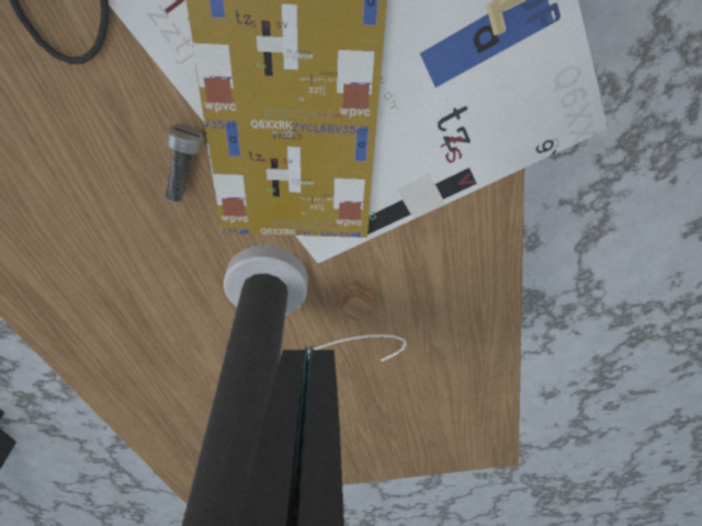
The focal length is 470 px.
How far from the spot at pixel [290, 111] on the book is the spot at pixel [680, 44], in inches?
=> Approx. 37.6 in.
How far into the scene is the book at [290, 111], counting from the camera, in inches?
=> Approx. 15.6 in.
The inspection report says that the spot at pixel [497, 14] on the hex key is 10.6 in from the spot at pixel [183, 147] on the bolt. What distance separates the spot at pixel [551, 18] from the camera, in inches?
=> Approx. 14.2 in.
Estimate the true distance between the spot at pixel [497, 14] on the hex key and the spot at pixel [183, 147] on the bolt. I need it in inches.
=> 10.6 in.
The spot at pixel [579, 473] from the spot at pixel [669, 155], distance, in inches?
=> Approx. 61.7 in.
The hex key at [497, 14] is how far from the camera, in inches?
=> Approx. 13.8 in.
